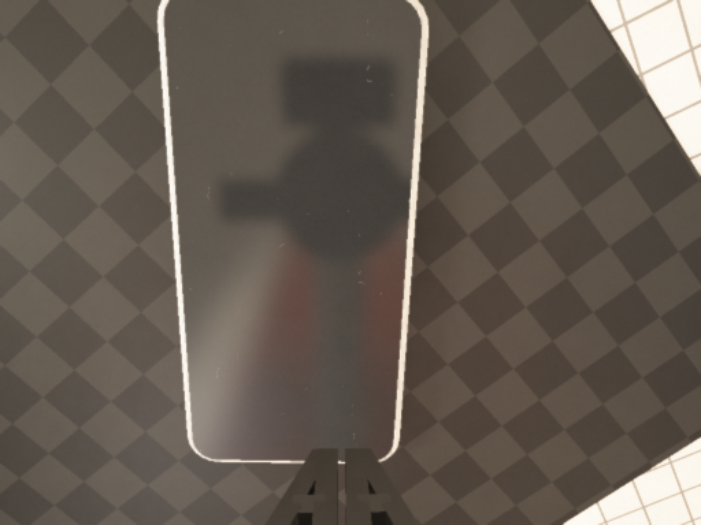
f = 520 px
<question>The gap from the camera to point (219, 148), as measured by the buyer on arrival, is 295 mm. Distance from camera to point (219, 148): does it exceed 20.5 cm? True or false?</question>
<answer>true</answer>
